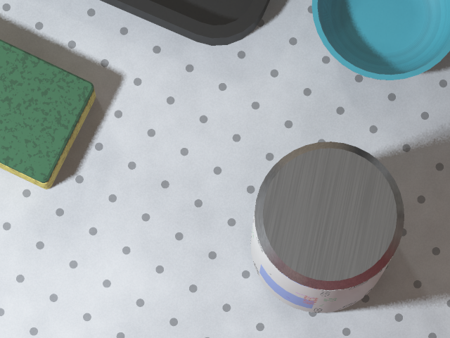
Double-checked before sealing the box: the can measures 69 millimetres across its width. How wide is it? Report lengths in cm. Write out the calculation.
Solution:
Physical span = 6.9 cm (given)
No estimate is needed, so the answer is 6.9 cm.
